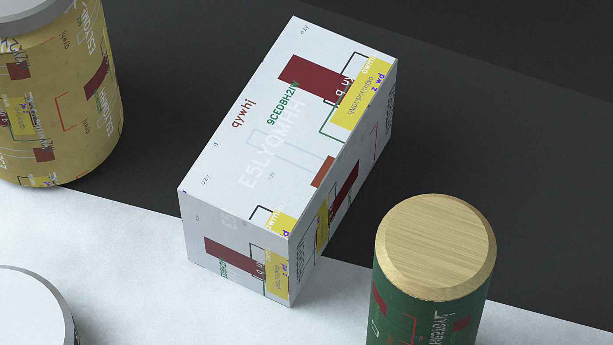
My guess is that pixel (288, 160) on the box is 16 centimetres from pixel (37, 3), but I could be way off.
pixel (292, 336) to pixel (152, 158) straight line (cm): 14
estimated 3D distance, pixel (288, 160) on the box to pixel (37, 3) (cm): 14
